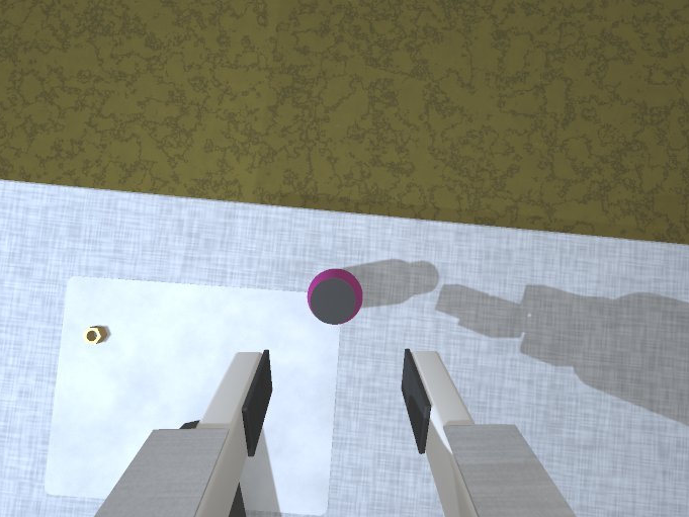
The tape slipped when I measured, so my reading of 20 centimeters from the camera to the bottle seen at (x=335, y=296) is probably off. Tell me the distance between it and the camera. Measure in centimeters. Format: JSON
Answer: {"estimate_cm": 18.6}
